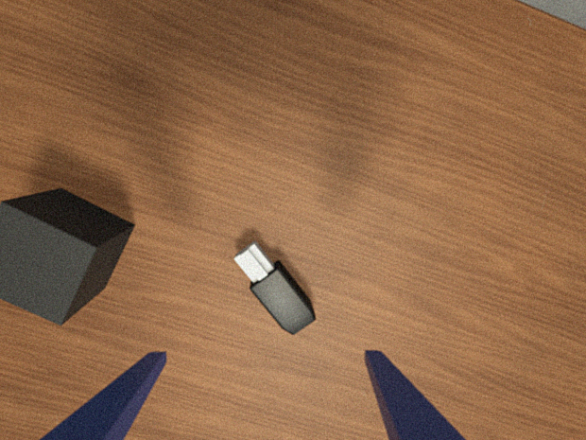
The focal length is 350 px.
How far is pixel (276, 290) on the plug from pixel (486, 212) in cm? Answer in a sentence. The 3D distance between pixel (276, 290) on the plug and pixel (486, 212) comes to 10.8 cm.
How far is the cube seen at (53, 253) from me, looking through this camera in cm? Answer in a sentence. Seen from the camera, the cube seen at (53, 253) lies at a depth of 13.1 cm.
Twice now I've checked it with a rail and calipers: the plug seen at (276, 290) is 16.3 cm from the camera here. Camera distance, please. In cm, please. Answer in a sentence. The plug seen at (276, 290) has a depth from the camera of 16.3 cm.
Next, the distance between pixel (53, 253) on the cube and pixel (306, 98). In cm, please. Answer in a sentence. Measured point to point, pixel (53, 253) on the cube and pixel (306, 98) are 11.8 cm apart.
